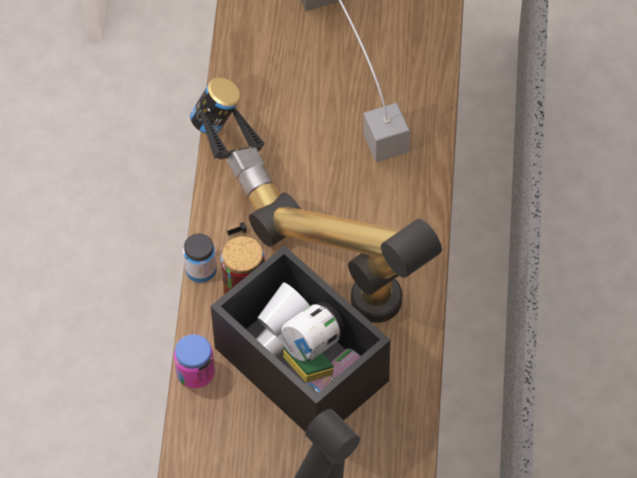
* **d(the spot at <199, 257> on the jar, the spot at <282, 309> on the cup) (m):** 0.22
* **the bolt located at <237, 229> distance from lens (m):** 4.99
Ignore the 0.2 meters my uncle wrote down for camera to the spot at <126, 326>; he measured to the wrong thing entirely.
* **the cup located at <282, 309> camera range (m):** 4.75
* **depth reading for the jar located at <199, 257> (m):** 4.86
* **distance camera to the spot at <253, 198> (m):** 4.96
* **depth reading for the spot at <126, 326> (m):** 5.81
